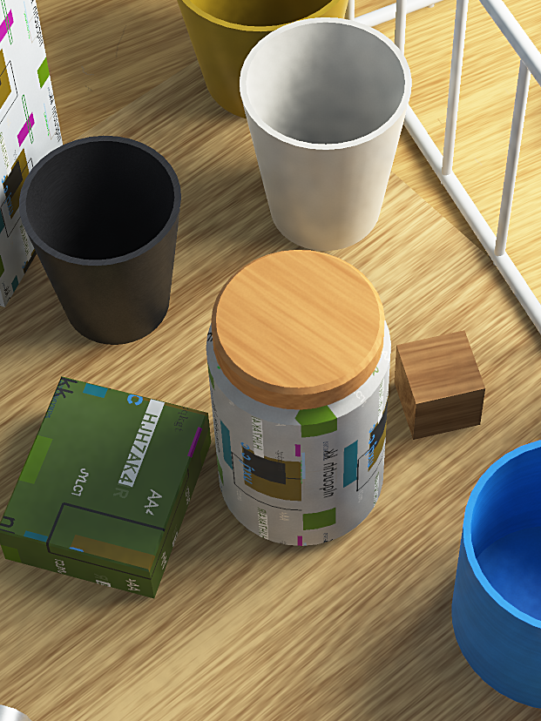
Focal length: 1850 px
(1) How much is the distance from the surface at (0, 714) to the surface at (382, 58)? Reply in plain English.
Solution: The direct distance between the surface at (0, 714) and the surface at (382, 58) works out to 341 mm.
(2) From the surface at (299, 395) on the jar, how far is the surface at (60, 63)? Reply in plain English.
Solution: Straight-line distance, the surface at (299, 395) on the jar to the surface at (60, 63): 333 mm.
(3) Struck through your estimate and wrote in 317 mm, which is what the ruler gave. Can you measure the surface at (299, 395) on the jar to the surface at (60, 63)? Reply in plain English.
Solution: In the real scene, the surface at (299, 395) on the jar and the surface at (60, 63) are separated by 317 mm, point to point.
